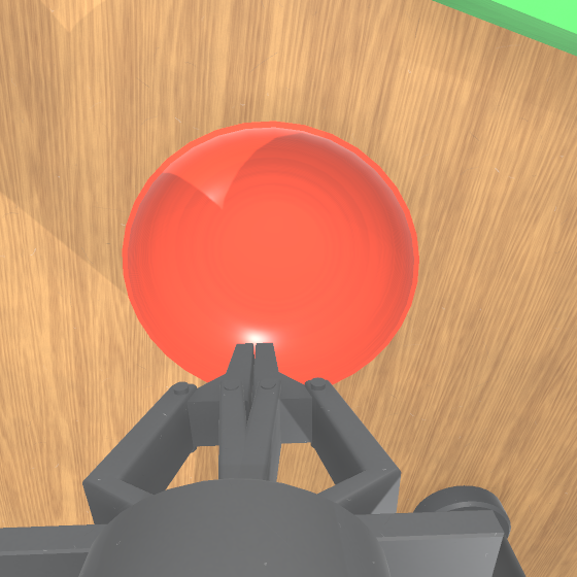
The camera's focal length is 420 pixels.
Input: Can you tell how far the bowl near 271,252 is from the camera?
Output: 297 millimetres
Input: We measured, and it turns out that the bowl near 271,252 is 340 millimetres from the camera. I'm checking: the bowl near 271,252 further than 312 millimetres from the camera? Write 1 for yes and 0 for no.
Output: 1
